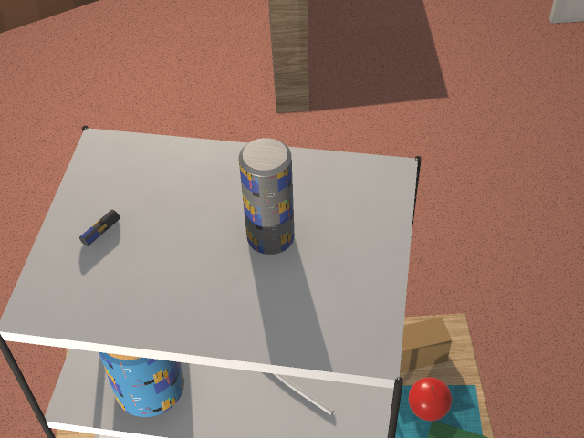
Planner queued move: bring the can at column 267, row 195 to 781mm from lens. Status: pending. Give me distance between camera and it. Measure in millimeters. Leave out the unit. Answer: 873
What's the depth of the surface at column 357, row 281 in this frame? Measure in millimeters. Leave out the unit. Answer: 926
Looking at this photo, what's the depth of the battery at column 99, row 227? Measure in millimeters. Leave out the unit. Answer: 967
